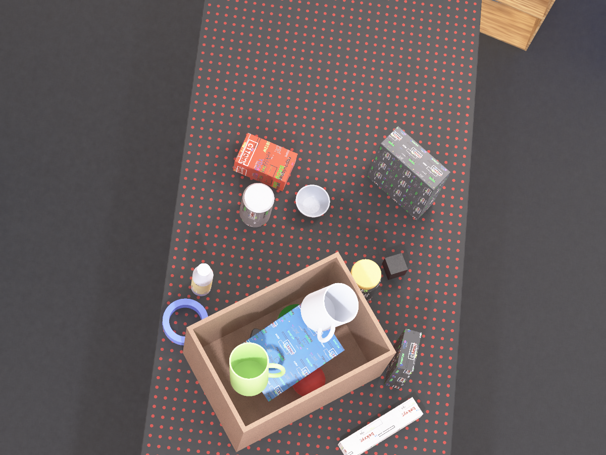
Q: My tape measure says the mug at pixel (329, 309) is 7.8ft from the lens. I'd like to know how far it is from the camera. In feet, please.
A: That's 7.8ft.
